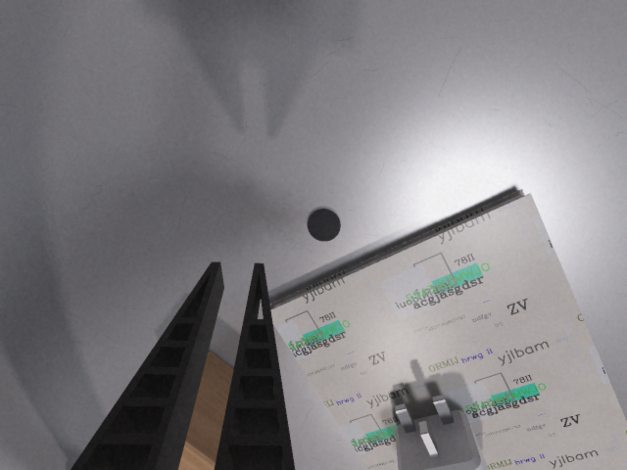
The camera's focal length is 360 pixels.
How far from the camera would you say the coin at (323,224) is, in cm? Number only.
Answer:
19.6
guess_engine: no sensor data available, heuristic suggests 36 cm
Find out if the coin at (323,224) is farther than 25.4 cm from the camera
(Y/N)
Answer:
N
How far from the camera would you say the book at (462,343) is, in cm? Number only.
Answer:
19.6
